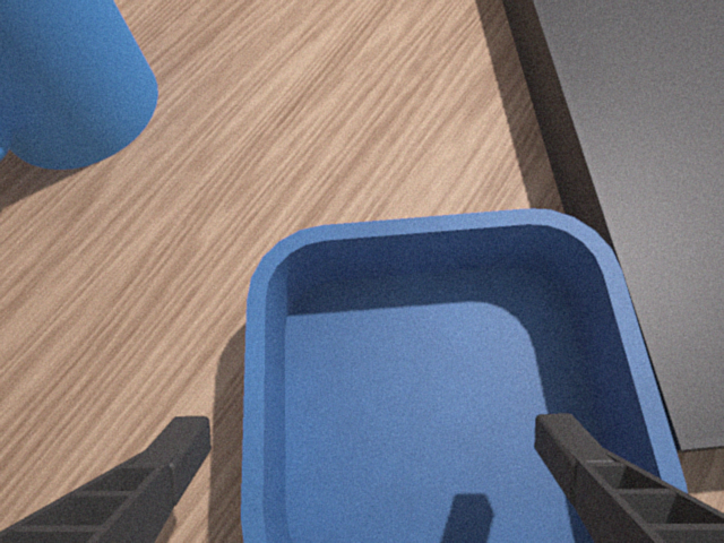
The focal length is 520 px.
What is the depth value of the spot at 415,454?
Close to 0.164 m.
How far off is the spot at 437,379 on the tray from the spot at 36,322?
It's about 0.148 m.
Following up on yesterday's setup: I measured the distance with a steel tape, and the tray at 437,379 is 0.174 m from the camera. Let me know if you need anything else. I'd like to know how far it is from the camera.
The camera is 0.174 m from the tray at 437,379.
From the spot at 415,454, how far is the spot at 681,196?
I get 0.141 m.
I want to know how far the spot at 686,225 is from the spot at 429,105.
I get 0.112 m.
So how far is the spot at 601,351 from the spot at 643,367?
Straight line: 0.018 m.
